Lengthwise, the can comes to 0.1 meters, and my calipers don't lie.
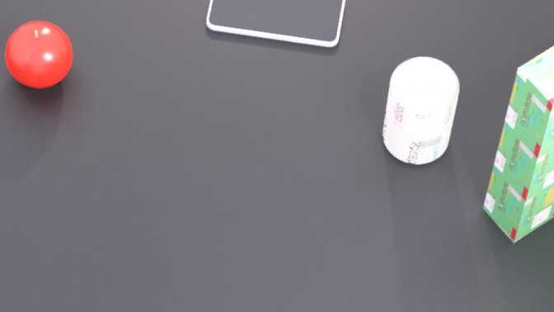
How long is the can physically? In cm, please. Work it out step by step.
True size = 10.0 cm (your figure)
No estimate is needed, so the answer is 10.0 cm.
